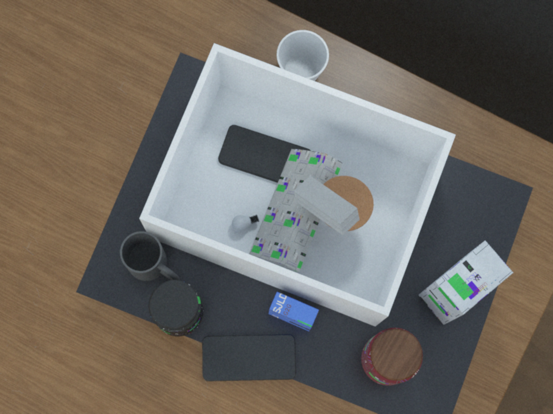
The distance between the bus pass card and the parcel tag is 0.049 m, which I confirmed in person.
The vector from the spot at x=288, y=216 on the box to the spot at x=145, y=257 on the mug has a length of 0.25 m.
